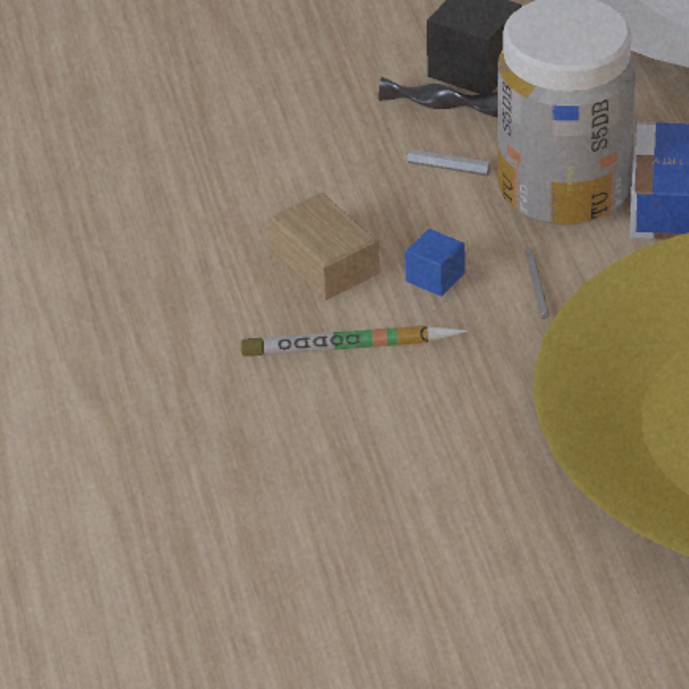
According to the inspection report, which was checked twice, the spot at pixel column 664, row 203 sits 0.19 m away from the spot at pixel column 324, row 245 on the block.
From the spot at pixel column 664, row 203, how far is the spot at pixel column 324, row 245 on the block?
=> 0.19 m
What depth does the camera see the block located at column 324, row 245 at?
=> About 1.52 m
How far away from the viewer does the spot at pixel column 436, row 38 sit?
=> About 1.65 m
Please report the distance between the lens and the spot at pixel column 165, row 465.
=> About 1.44 m
